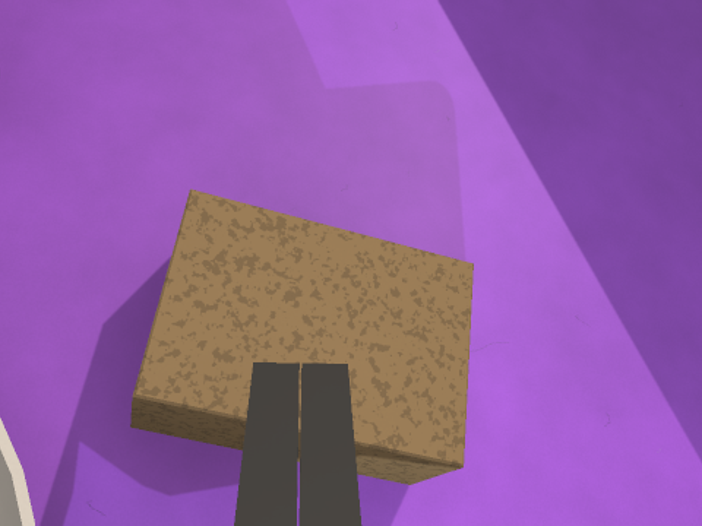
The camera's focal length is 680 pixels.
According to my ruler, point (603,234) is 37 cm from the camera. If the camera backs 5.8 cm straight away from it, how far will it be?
42.8 cm

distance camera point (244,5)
Approx. 36.3 cm

